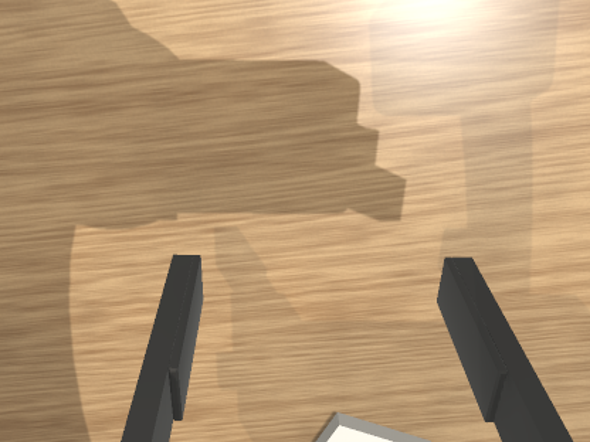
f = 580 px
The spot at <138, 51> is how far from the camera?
16.3 cm

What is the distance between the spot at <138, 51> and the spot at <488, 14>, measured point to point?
9.8 cm

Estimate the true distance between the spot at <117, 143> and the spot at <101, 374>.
9.9 cm

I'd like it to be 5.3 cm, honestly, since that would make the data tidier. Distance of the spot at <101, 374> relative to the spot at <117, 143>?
9.9 cm

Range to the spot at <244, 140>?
17.8 cm

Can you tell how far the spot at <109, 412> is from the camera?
23.7 cm

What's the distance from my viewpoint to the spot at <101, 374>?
22.6 cm

